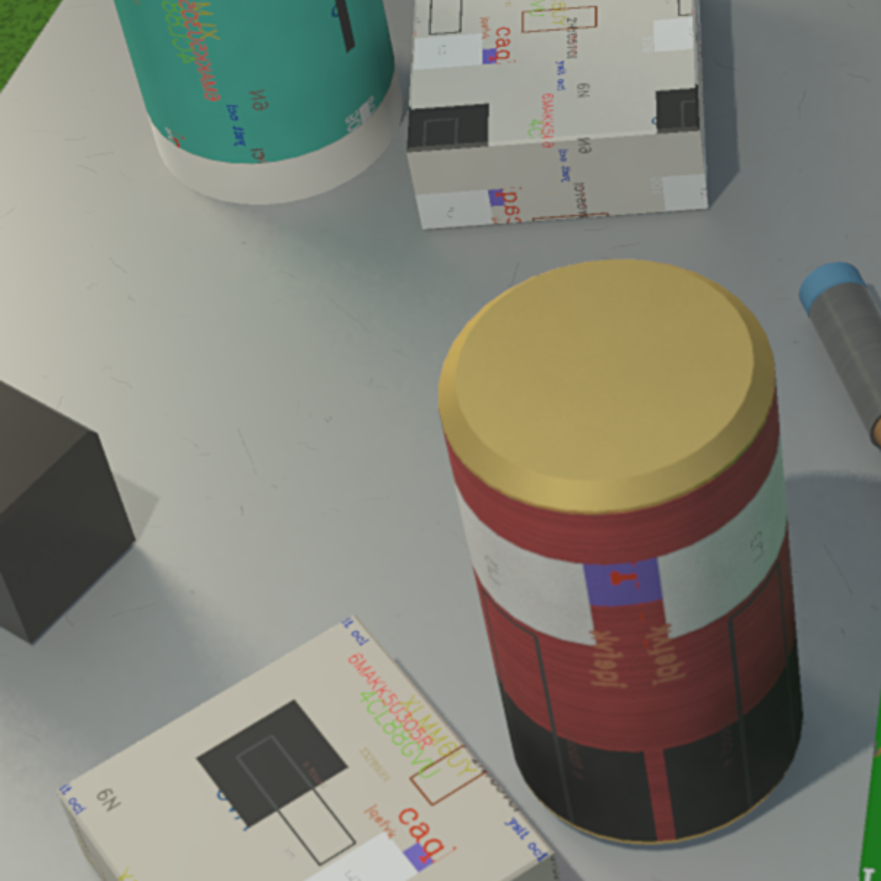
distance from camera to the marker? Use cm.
69.9 centimeters.

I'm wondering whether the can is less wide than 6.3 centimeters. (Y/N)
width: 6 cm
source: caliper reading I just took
Y.

